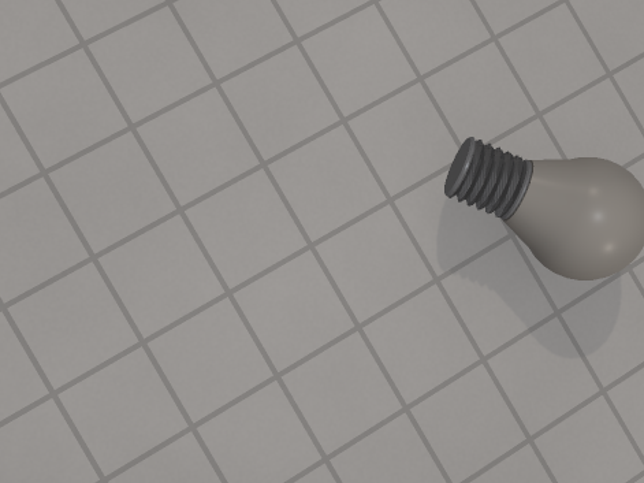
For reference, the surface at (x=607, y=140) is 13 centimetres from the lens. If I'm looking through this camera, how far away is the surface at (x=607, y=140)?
The camera is separated from the surface at (x=607, y=140) by 13 centimetres.
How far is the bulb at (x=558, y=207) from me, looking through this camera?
The bulb at (x=558, y=207) sits 11 centimetres from the camera.
